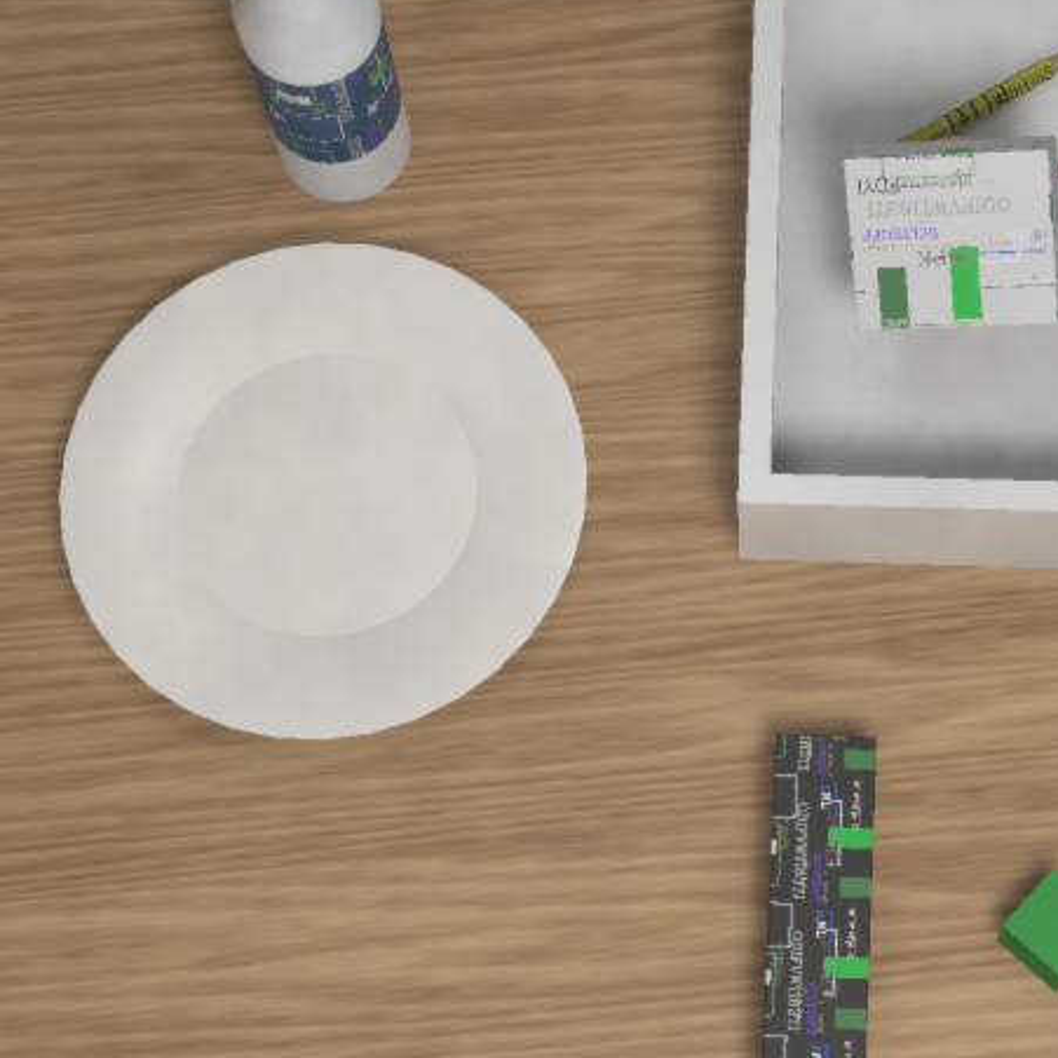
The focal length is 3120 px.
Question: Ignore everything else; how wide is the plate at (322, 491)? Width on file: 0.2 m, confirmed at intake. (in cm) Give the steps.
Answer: Actual span = 20.0 cm (from the question)
There's nothing to calculate: the width is 20.0 cm.
